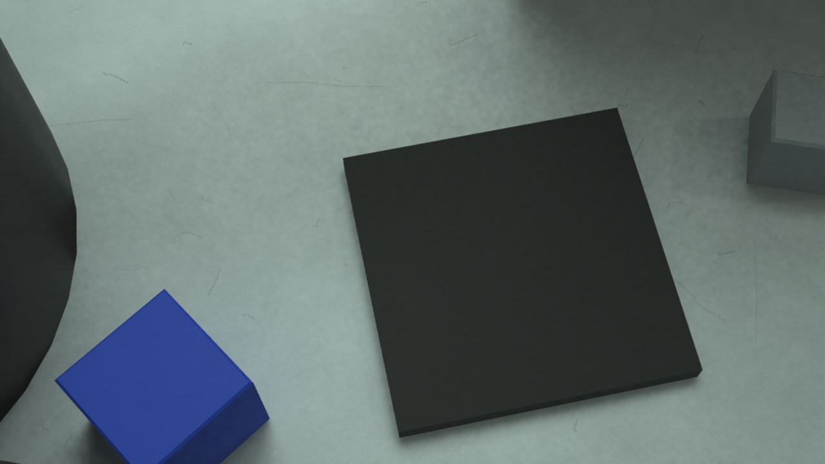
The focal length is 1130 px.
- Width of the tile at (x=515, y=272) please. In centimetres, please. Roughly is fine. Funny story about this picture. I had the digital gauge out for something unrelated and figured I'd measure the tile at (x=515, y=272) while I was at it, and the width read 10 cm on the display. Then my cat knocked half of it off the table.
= 10
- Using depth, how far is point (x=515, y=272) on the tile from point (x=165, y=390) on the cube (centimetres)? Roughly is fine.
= 12
